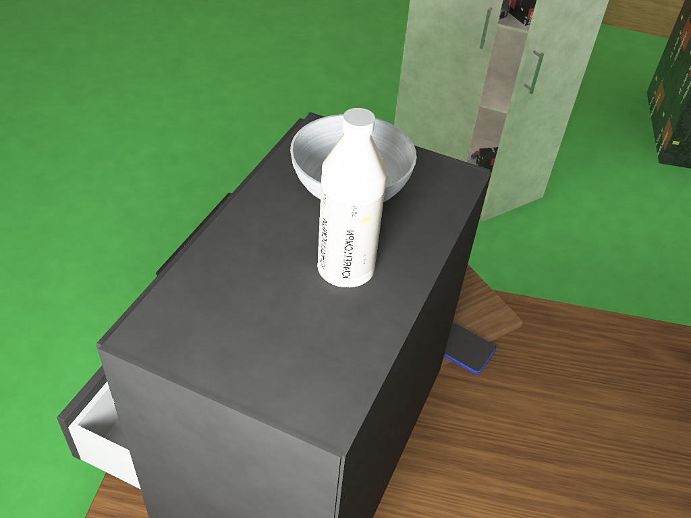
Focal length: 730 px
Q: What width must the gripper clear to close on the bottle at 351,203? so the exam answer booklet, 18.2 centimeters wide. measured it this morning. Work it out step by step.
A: Depth ≈ 73.2 cm
Endpoints: (320, 196), (383, 199)
Span in the image = √((383 - 320)² + (199 - 196)²) = 63 px
Physical span = depth · span in the image / focal length = 73.2 · 63 / 730 = 6.3 cm
